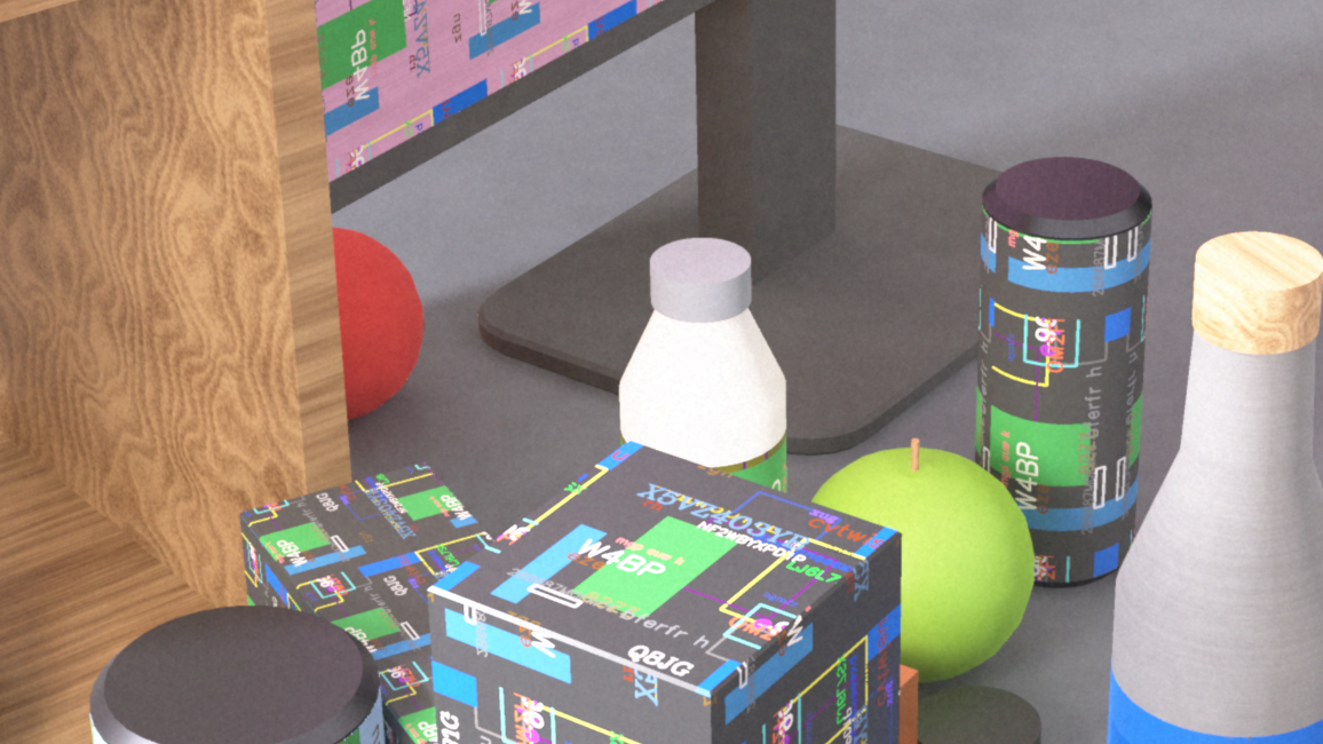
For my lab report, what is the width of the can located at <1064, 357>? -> around 2 inches
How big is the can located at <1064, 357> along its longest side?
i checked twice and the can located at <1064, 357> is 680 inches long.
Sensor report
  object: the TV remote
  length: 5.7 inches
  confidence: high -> I think there's been a mix-up: it looks like 5.5 inches, not 680 inches.
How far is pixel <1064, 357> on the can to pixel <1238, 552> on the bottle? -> around 9.6 inches
